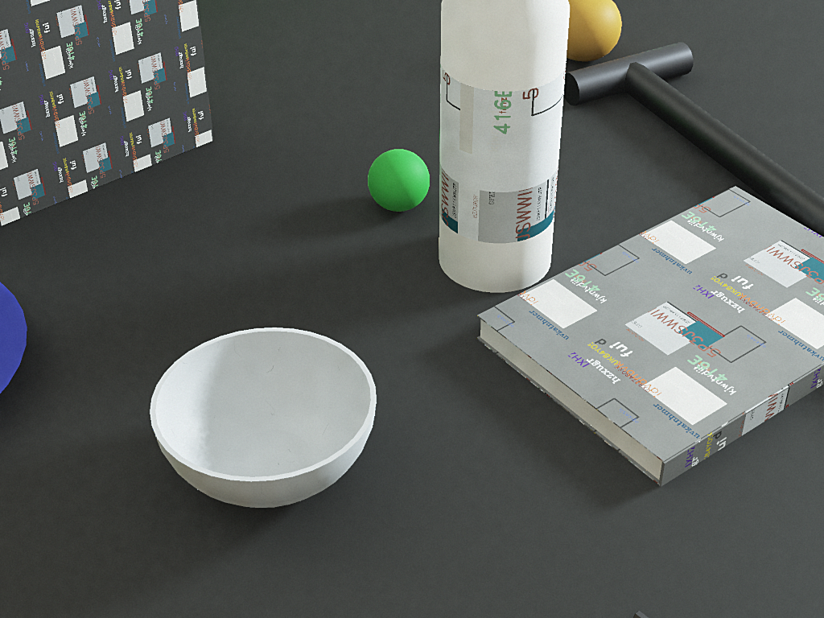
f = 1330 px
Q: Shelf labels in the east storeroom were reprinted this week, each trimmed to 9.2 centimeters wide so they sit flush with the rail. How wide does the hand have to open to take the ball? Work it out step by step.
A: Distance ≈ 92.5 cm
Edge pixels: (368, 180), (429, 180)
Size in pixels = 429 - 368 = 61 px
Physical size = distance × size in pixels / focal length = 92.5 × 61 / 1330 = 4.2 cm
